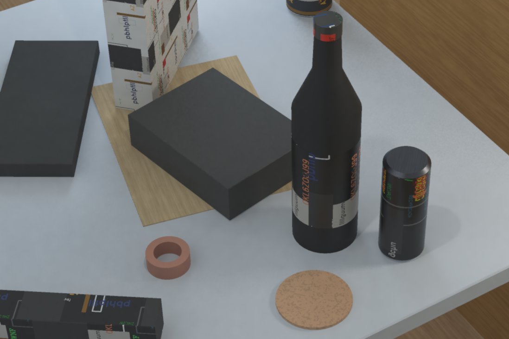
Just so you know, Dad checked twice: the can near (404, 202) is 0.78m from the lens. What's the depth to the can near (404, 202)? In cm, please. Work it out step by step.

Distance = 78.0 cm (as stated)
There's nothing to calculate: the depth is 78.0 cm.
